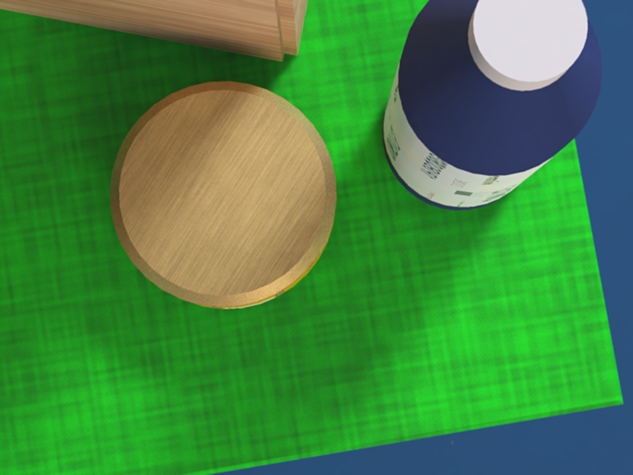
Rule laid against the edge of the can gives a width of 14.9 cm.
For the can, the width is 14.9 cm.
